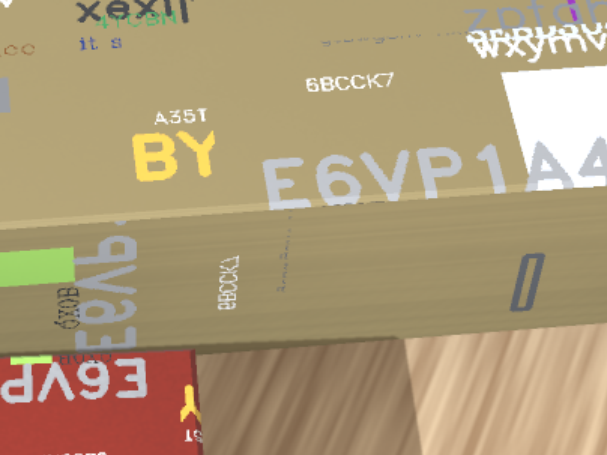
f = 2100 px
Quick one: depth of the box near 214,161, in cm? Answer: 30.6
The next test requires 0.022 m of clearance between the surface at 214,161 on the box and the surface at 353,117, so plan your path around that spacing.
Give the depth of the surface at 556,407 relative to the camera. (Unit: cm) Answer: 32.9
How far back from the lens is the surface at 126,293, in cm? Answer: 31.4
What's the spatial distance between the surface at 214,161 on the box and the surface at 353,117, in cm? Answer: 2.3
